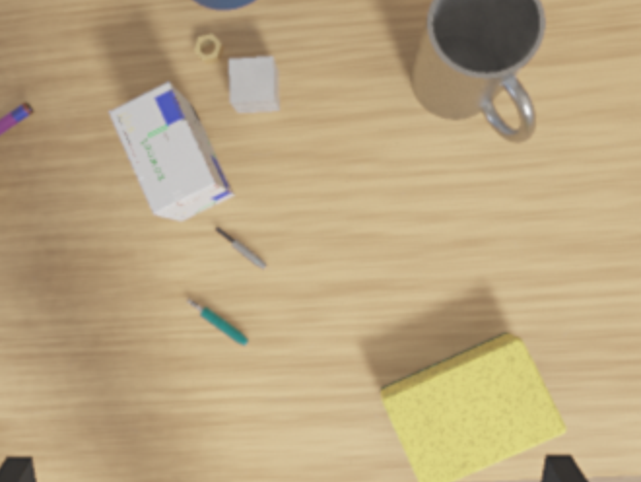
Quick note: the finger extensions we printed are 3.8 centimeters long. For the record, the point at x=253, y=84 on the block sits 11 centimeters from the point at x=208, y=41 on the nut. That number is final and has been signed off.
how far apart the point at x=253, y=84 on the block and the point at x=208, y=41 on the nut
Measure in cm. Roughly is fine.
11 centimeters
